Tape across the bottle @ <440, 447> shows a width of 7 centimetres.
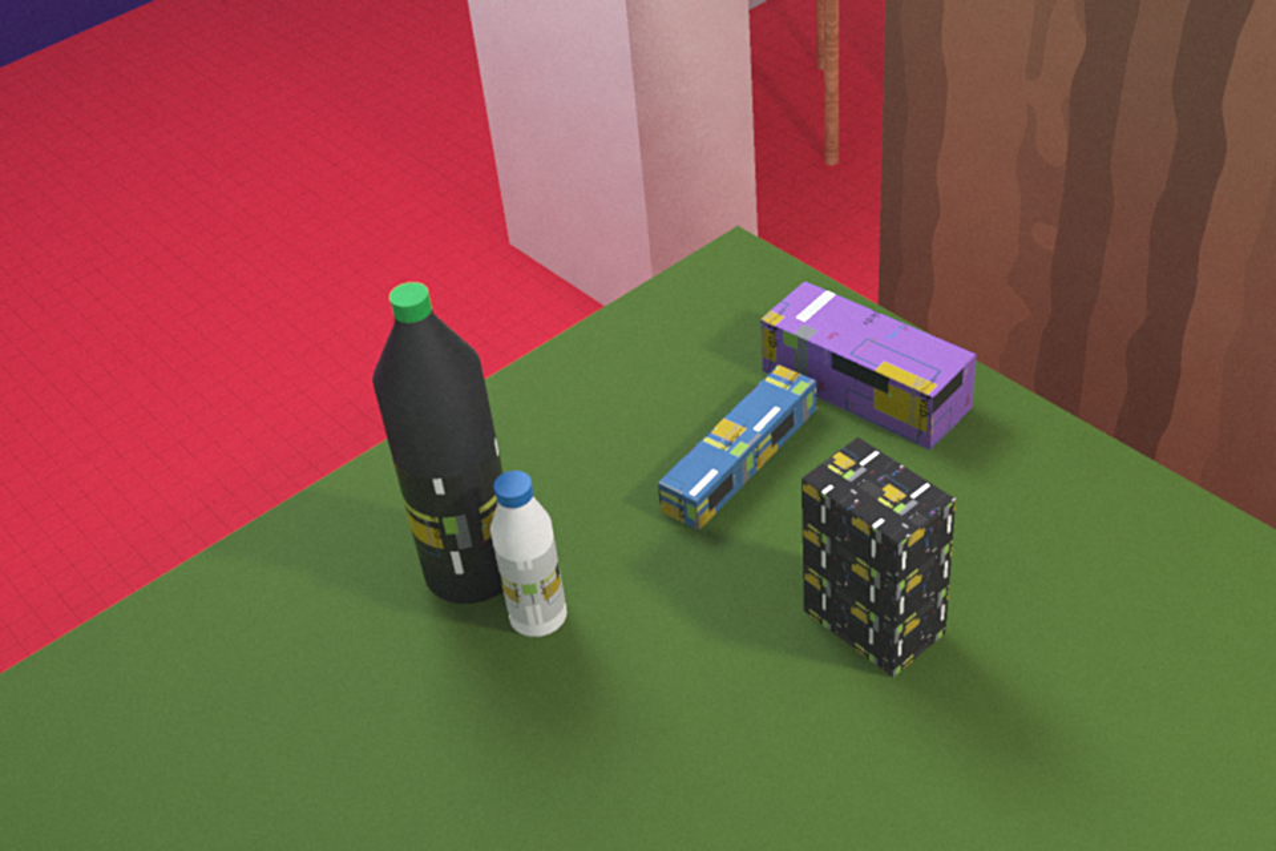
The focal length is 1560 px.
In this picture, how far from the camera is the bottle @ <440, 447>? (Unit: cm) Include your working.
Physical size = 7.0 cm (from the question)
Endpoints: (390, 453), (495, 432)
Size in the image = sqrt((495 - 390)^2 + (453 - 432)^2) = 107 px
Depth = focal length * physical size / size in the image = 1560 * 7.0 / 107 = 102.1 cm
